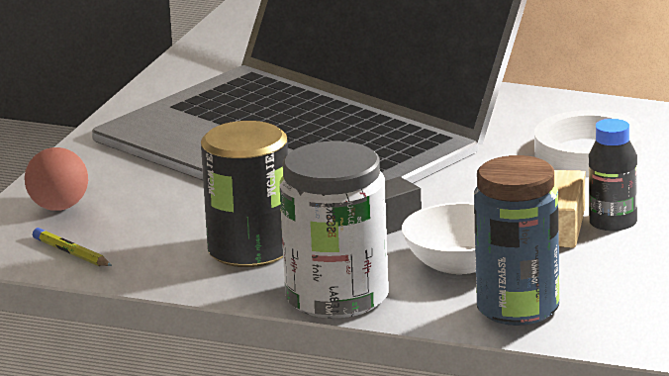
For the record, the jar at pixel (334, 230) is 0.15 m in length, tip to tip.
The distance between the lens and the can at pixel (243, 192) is 2.76 m.
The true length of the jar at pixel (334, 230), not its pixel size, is 0.15 m.
